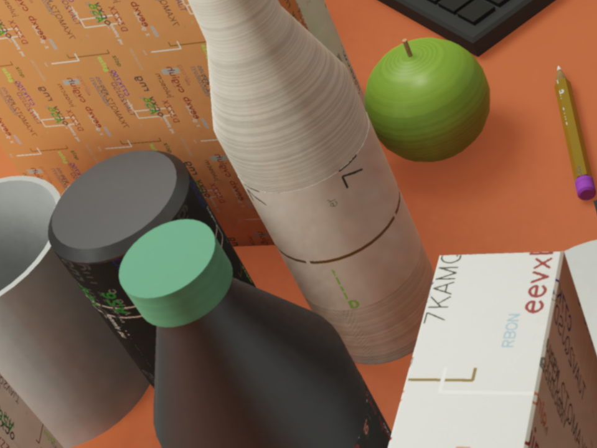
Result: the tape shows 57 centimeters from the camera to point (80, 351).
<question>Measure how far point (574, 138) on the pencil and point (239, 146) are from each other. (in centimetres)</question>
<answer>20.6 centimetres</answer>
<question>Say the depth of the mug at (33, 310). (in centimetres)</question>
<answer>54.5 centimetres</answer>
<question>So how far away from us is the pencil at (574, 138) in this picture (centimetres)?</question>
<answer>61.1 centimetres</answer>
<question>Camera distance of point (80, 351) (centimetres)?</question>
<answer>57 centimetres</answer>
